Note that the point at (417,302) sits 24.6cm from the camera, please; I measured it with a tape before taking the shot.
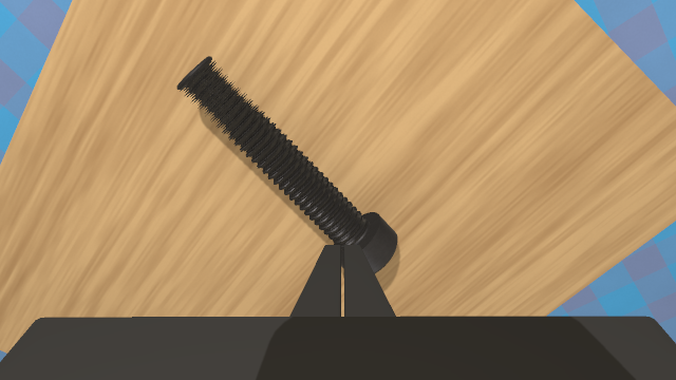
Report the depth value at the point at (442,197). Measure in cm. 21.4cm
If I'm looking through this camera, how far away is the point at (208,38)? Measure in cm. 18.2cm
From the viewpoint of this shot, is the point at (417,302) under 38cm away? yep
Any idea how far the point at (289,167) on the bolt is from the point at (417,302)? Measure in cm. 11.8cm
